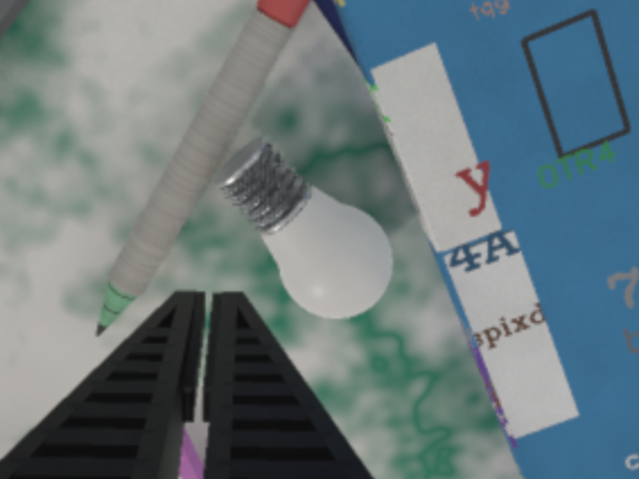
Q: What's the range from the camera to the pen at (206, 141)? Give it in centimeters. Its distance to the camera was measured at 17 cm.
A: It's 17 cm, as stated.
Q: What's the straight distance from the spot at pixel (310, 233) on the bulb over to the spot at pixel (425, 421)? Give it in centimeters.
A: I get 8.1 cm.
